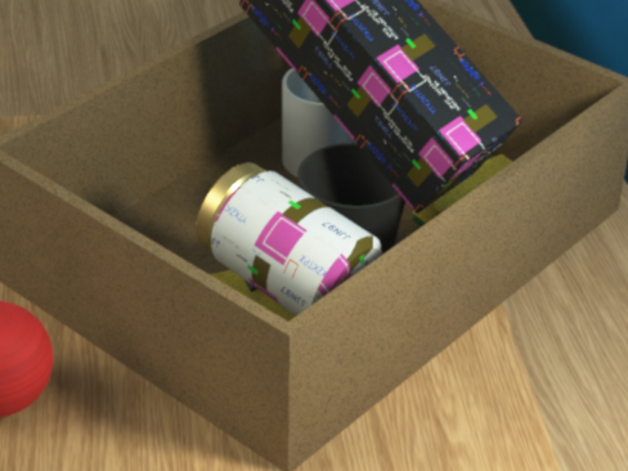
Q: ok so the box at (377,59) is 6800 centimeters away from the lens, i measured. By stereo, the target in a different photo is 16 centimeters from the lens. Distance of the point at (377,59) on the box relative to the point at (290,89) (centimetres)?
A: About 21 centimeters, straight-line.
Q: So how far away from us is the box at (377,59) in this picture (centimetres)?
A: That 6800 centimeters doesn't fit this picture. I'd estimate 104 centimeters.
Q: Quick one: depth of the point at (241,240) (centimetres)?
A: 101 centimeters.
